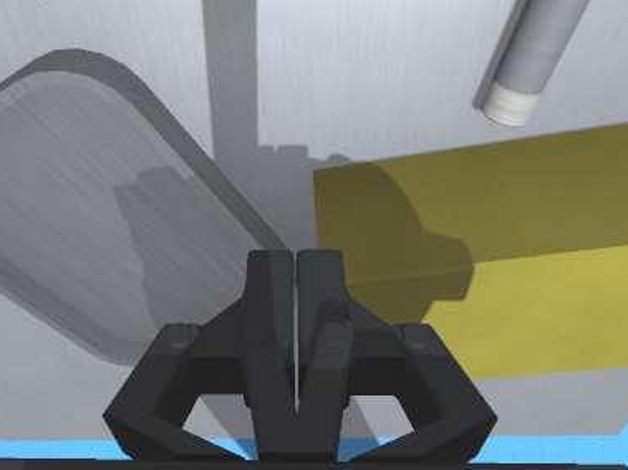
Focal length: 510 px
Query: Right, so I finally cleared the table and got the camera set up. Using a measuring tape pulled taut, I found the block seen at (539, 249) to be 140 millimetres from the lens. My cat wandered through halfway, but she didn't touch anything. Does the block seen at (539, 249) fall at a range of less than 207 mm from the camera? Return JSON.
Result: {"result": true}
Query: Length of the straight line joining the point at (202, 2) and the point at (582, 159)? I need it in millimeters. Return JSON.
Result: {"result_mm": 123}
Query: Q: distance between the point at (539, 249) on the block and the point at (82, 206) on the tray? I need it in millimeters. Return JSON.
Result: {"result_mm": 152}
